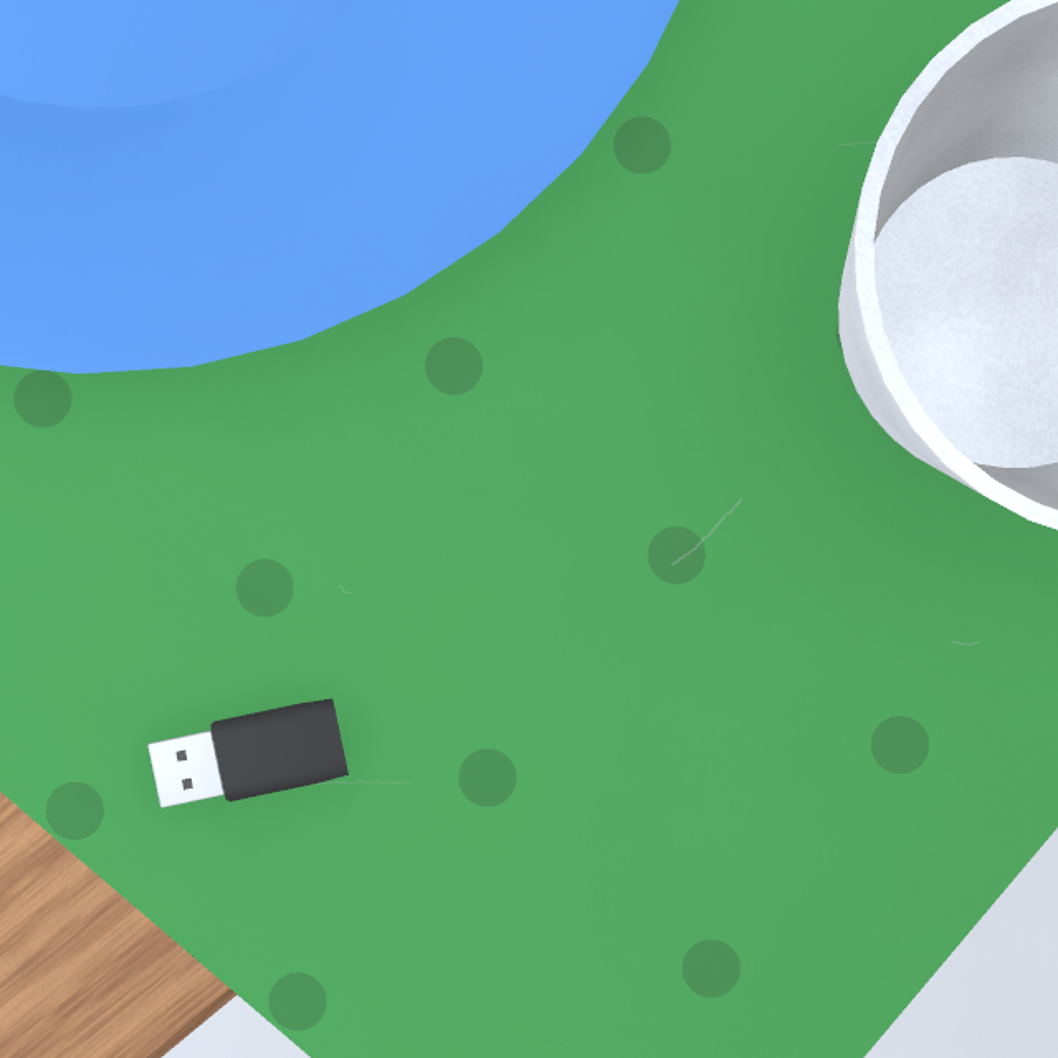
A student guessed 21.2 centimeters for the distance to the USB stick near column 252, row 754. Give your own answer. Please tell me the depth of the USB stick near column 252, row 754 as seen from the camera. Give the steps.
Real span ≈ 1.5 cm
Opposite edges: (239, 716), (255, 795)
Apparent span = √((255 − 239)² + (795 − 716)²) = 81 px
Focal length ≈ 3310 px
Distance from the camera = focal length × real span / apparent span = 3310 × 1.5 / 81 = 61.3 cm
